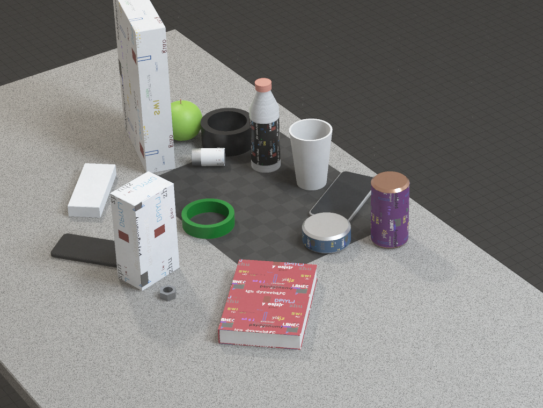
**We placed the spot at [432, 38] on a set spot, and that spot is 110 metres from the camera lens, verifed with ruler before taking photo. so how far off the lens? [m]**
I think there's been a mix-up: it looks like 4.99 metres, not 110 metres.

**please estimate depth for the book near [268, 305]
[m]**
2.75 metres

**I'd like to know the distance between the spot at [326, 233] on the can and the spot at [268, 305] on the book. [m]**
0.22 metres

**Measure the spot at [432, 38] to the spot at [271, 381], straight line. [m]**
2.53 metres

